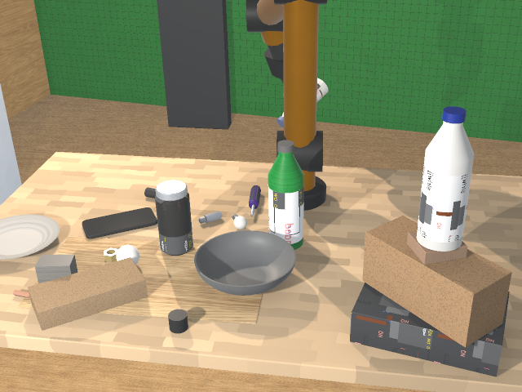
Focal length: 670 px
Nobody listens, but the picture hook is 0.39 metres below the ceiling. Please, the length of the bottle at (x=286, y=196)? I'd say 0.19 metres.
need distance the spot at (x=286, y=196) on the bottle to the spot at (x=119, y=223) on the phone Straight line: 0.37 metres.
